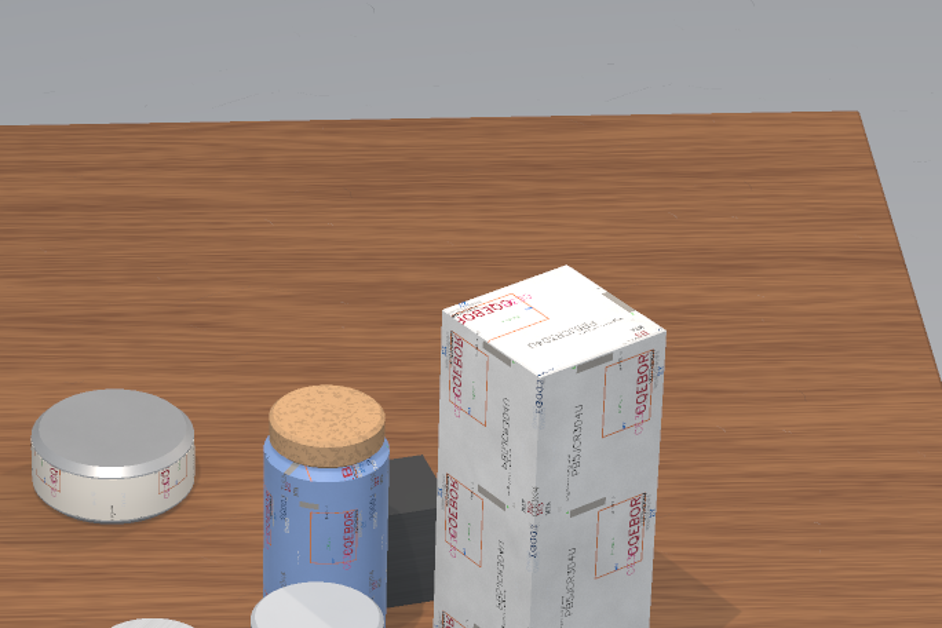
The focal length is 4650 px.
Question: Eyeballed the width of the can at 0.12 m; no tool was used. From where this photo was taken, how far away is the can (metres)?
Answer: 2.4 m.

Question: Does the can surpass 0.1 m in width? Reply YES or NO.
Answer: NO.

